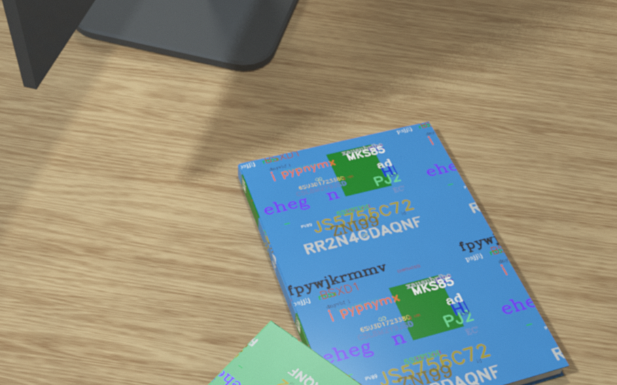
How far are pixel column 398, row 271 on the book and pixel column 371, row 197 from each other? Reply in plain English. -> 6.3 cm
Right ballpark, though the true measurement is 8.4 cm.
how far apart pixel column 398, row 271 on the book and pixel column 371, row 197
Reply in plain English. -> The answer is 8.4 cm.
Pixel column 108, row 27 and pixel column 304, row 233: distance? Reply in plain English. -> I get 34.2 cm.
